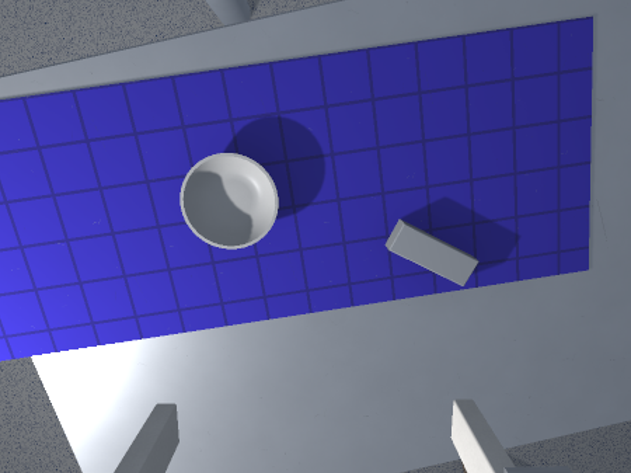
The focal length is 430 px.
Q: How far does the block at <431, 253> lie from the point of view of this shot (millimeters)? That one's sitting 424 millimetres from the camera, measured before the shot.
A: 424 millimetres from the camera.
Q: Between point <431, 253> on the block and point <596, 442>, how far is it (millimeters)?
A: Straight line: 1694 millimetres.
